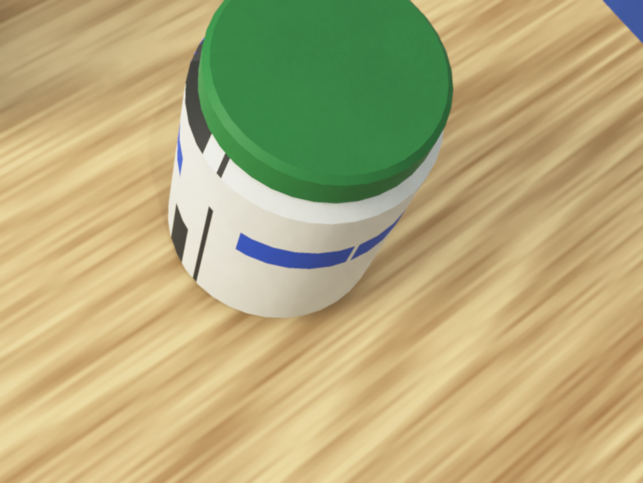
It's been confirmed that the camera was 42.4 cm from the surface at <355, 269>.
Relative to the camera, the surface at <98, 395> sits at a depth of 43.3 cm.
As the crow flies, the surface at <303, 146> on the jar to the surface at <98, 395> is 16.1 cm.
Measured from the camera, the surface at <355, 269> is 42.4 cm away.
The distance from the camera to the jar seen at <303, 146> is 34 cm.
